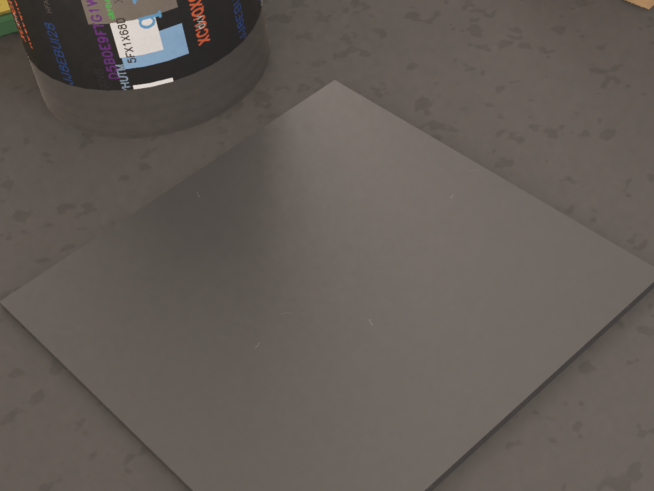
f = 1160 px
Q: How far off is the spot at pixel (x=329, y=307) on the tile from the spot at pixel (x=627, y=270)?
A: around 6.1 centimetres
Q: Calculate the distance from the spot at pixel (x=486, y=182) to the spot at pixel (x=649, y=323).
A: around 5 centimetres
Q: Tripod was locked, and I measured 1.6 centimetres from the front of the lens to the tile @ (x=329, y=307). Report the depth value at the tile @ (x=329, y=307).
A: About 23.5 centimetres, going by the photo. Is 1.6 centimetres a typo?
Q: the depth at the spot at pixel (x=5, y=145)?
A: around 28.6 centimetres
